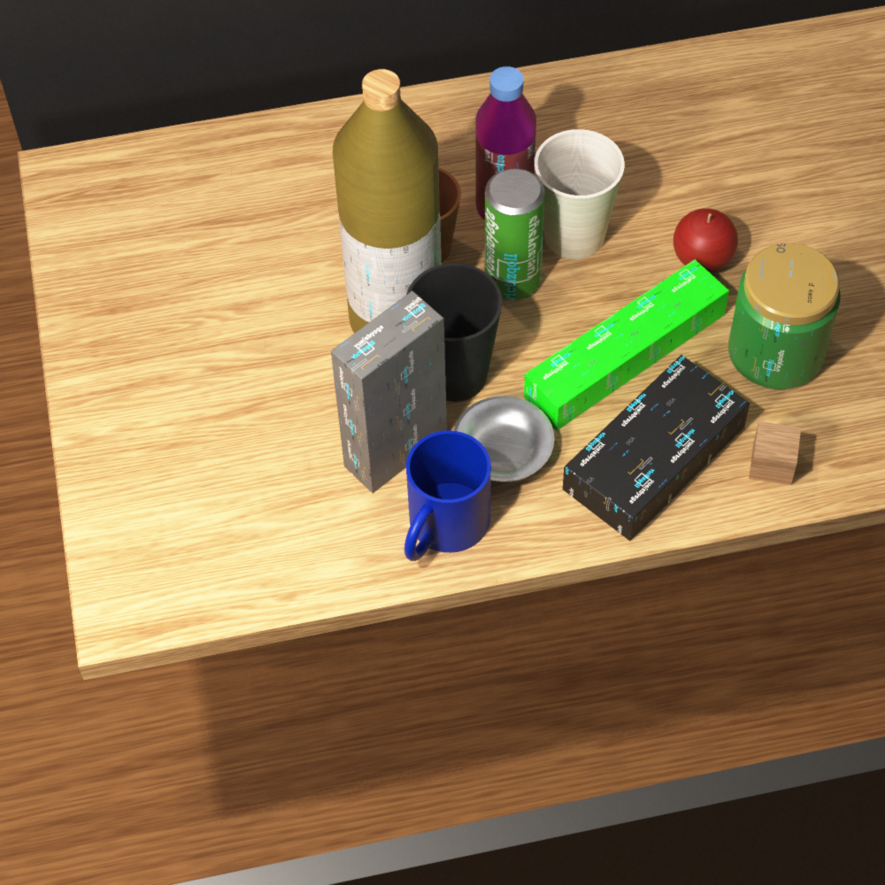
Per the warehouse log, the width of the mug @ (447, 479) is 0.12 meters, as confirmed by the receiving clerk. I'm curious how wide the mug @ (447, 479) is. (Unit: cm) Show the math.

True size = 12.0 cm (as stated)
No estimate is needed, so the answer is 12.0 cm.
